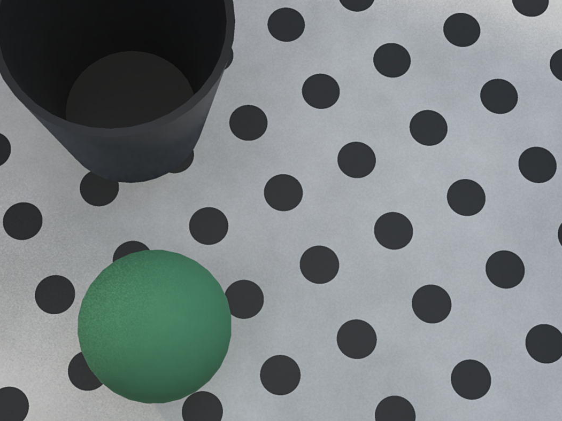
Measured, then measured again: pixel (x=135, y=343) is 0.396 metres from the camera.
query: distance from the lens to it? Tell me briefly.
Using the given value, 0.396 metres.
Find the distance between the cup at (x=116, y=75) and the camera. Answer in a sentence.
It's 0.469 metres away.
